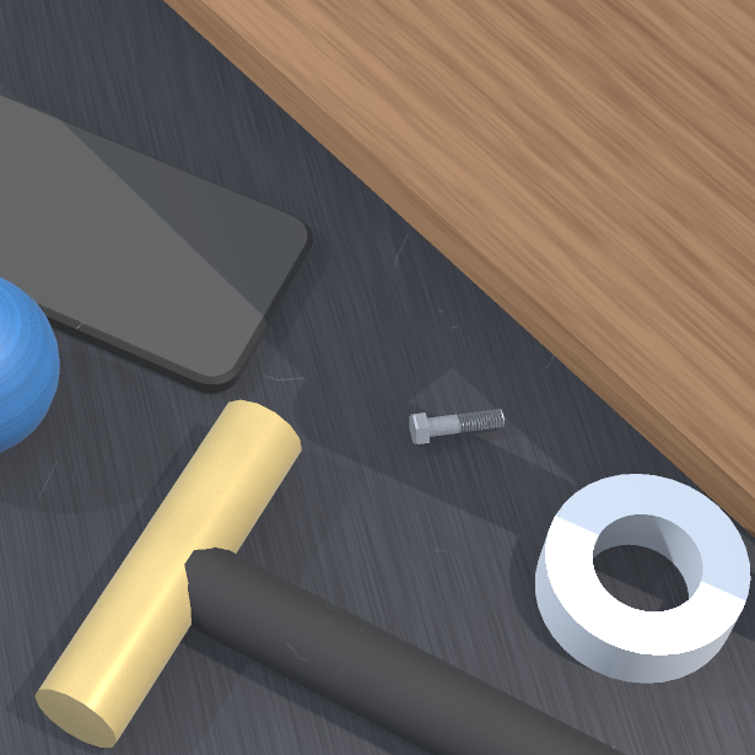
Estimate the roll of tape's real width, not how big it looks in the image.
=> 5.9 centimeters
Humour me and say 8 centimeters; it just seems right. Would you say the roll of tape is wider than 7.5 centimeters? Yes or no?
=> No
